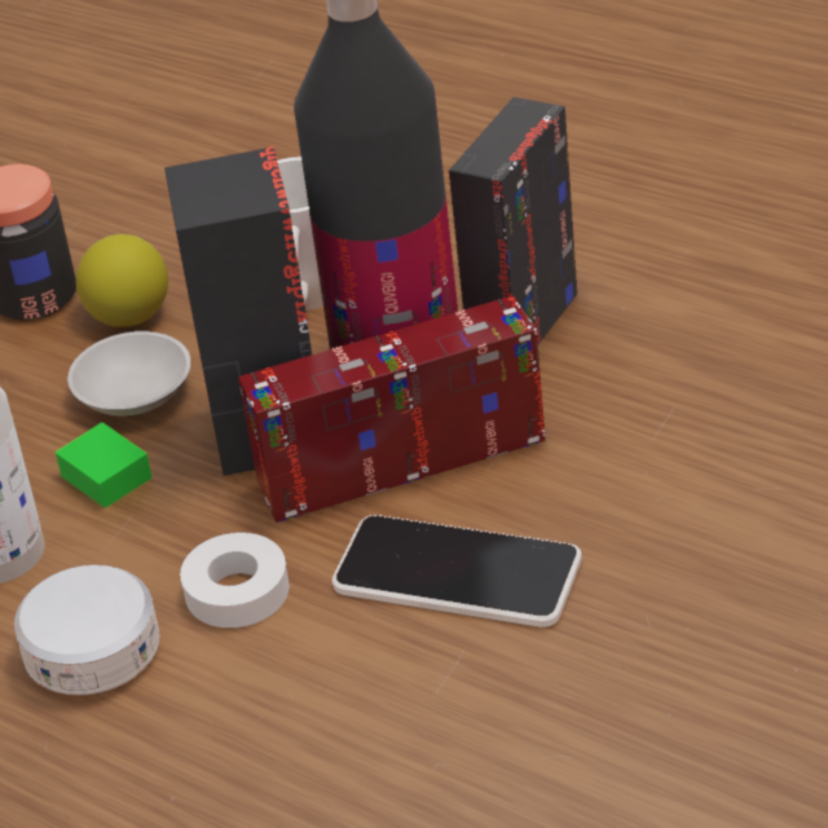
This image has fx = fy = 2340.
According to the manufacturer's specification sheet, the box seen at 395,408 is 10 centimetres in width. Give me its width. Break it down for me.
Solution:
Actual span ≈ 10.0 cm (given)
So the width is 10.0 cm.
